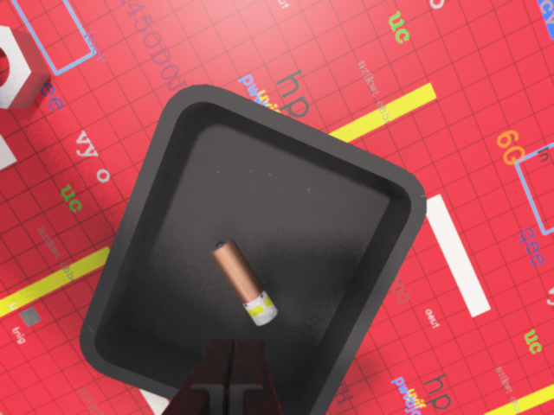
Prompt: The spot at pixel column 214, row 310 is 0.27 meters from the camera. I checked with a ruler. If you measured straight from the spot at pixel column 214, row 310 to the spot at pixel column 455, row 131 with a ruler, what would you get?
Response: 0.167 meters

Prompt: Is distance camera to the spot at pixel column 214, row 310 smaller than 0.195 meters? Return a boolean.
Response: false

